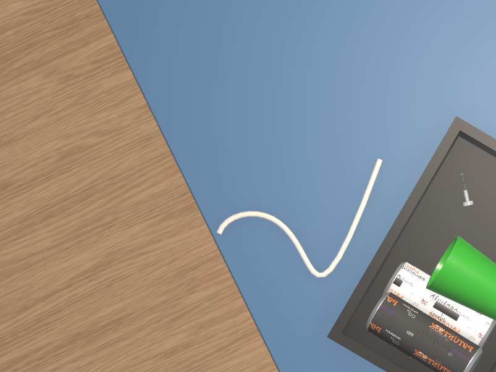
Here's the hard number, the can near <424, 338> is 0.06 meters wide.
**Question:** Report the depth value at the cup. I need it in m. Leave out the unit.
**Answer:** 3.62

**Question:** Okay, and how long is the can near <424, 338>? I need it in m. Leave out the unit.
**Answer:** 0.16

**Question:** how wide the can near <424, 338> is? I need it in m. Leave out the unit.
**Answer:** 0.06

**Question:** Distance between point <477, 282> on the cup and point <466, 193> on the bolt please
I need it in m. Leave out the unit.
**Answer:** 0.18

